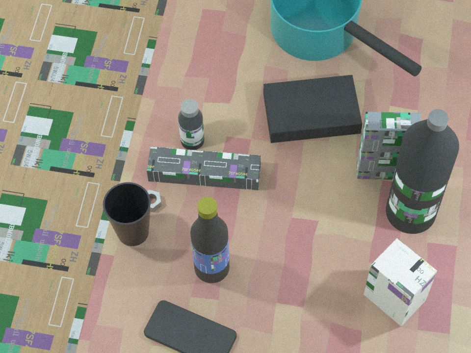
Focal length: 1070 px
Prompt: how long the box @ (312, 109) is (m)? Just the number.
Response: 0.17

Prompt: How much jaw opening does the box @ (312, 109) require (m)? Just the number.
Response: 0.11

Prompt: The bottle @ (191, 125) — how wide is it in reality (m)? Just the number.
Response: 0.04

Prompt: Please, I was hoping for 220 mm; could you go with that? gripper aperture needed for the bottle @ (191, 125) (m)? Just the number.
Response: 0.04

